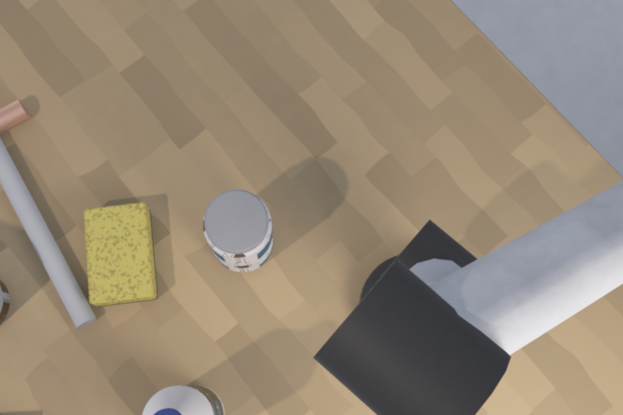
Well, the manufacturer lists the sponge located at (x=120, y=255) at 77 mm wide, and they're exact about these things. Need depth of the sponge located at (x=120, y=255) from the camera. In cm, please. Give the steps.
Real span = 7.7 cm (given)
Opposite edges: (87, 257), (153, 251)
Span in the image = √((153 − 87)² + (257 − 251)²) = 66 px
Focal length ≈ 760 px
Distance = focal length × real span ÷ span in the image = 760 × 7.7 ÷ 66 = 88.7 cm
